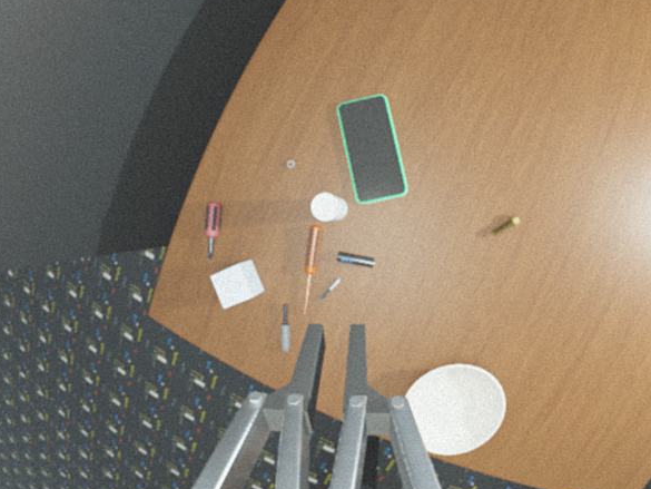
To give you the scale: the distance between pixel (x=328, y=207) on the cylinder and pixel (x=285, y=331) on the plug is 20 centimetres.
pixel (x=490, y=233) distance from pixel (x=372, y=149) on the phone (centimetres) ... 20
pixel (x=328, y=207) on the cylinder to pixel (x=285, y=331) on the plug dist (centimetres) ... 20
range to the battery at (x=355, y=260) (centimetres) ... 49
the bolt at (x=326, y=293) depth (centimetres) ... 51
